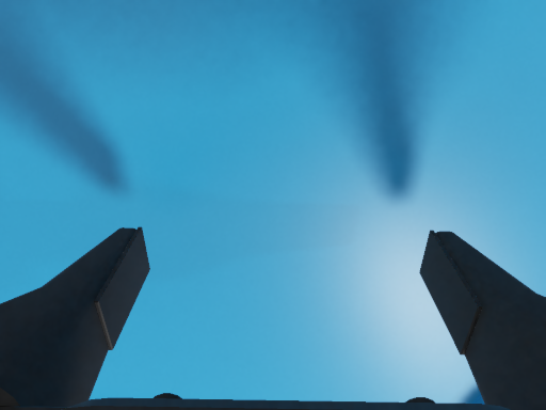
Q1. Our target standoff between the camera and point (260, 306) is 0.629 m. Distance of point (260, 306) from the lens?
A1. About 0.15 m.

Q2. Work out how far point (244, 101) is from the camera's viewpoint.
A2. About 0.108 m.

